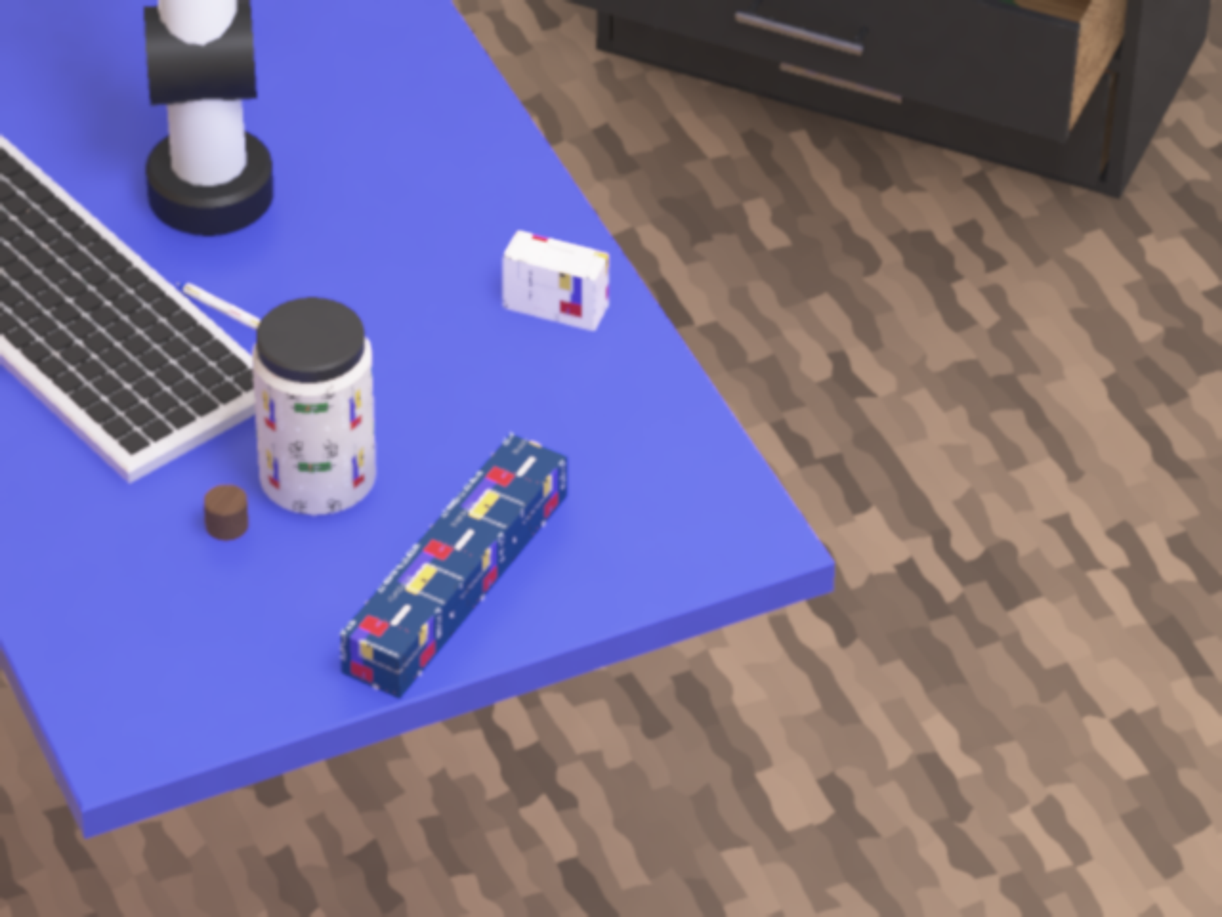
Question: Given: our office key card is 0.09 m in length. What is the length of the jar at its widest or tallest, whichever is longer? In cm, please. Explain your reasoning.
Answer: Distance from the camera: about 286.4 cm
Opposite edges: (309, 296), (318, 512)
Apparent size = sqrt((318 - 309)^2 + (512 - 296)^2) = 216 px
Focal length: about 4390 px
Real size = distance from the camera * apparent size / focal length = 286.4 * 216 / 4390 = 14.1 cm
